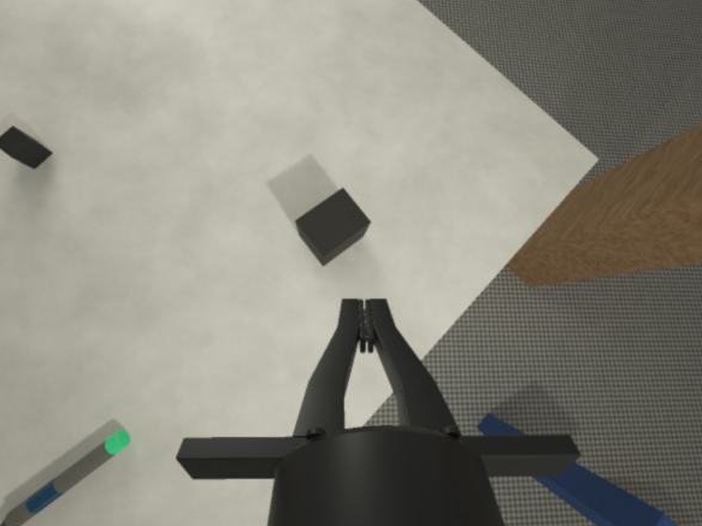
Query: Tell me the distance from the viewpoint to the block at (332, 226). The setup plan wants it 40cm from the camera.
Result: 32.2cm
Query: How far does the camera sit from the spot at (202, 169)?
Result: 38.3cm
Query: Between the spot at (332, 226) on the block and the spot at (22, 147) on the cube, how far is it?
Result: 38.1cm
